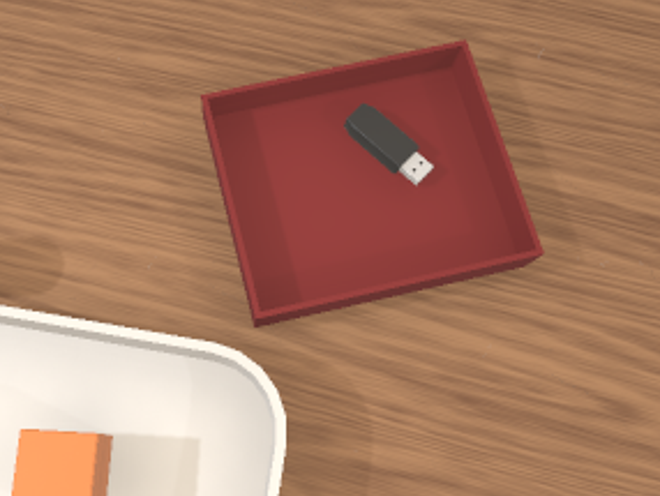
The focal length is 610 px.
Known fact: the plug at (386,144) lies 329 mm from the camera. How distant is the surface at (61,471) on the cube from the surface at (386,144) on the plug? 222 mm
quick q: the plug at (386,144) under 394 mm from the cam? yes
